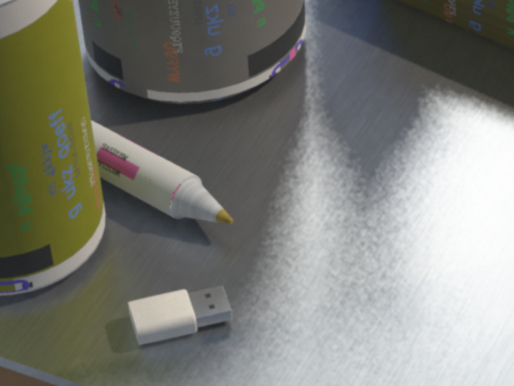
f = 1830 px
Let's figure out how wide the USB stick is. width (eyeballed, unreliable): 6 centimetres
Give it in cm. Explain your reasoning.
Distance: about 58.8 cm
Opposite edges: (175, 291), (185, 335)
Span in the image = sqrt((185 - 175)^2 + (335 - 291)^2) = 45 px
True span = distance * span in the image / focal length = 58.8 * 45 / 1830 = 1.4 cm
